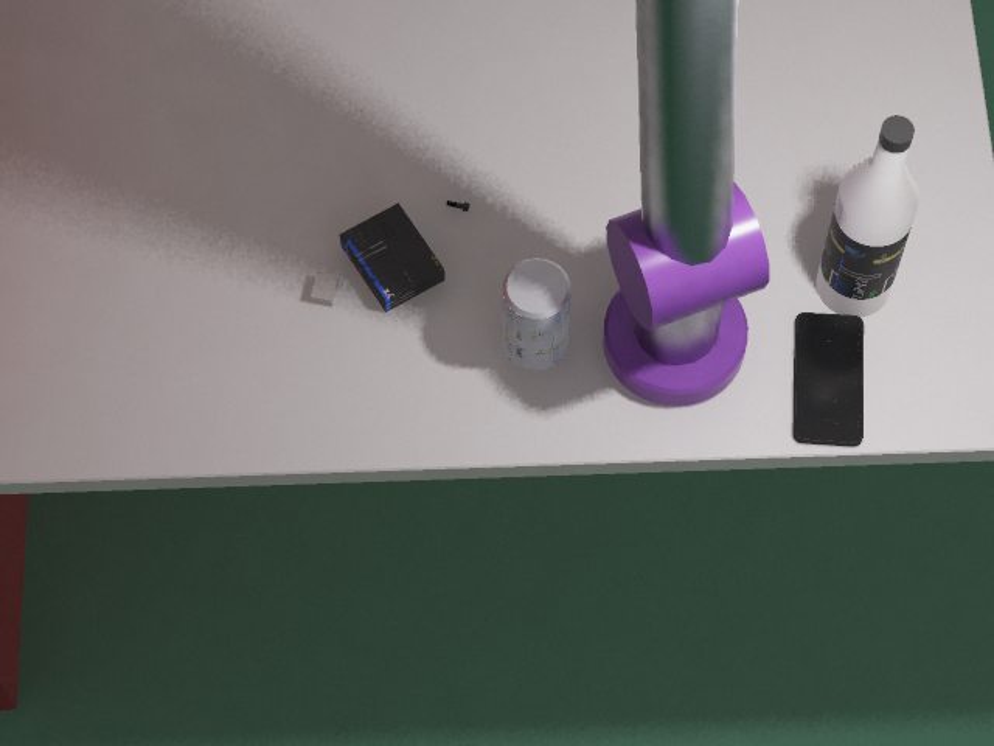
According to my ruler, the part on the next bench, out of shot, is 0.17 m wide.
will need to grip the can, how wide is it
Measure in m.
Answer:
The can: about 0.06 m.
